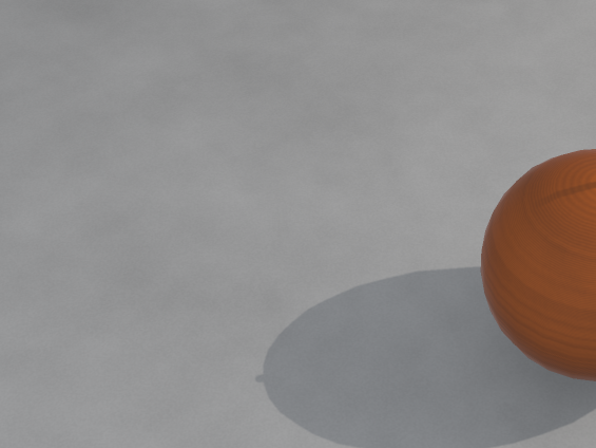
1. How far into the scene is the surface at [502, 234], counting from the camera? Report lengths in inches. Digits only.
13.3
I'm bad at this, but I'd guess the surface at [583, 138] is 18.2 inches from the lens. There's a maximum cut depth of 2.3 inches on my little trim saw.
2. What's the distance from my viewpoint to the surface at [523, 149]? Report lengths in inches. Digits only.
17.2
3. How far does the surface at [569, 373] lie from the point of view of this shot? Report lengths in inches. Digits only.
13.4
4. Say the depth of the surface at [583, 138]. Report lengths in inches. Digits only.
17.3
